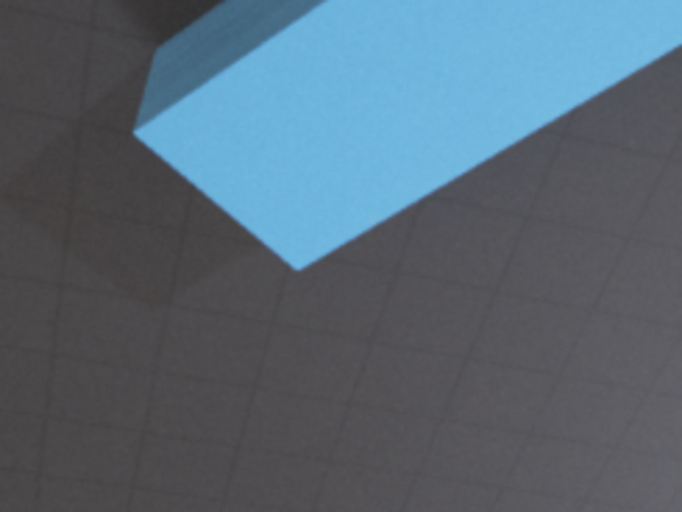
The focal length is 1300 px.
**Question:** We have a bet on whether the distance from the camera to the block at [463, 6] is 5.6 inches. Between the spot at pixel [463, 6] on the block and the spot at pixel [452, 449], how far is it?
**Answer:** Estimated: 5.1 inches.

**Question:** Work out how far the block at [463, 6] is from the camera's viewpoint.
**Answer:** Somewhere near 7.2 inches.

